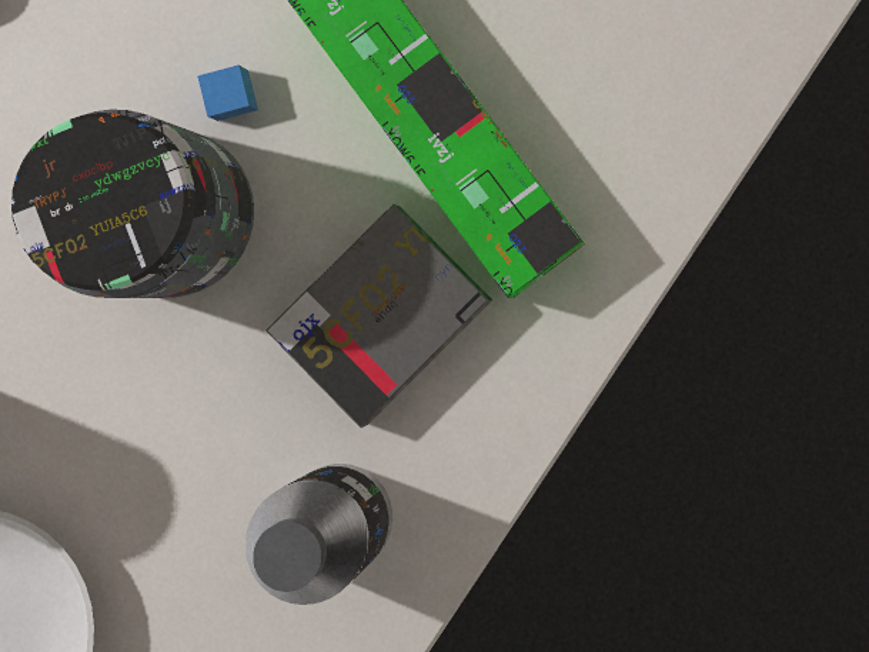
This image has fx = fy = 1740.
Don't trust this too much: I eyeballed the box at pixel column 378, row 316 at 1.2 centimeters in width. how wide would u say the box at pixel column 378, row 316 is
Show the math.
Depth ≈ 88.2 cm
Endpoints: (314, 379), (443, 250)
Size in the image = sqrt((443 - 314)^2 + (379 - 250)^2) = 182 px
True size = depth * size in the image / focal length = 88.2 * 182 / 1740 = 9.2 cm
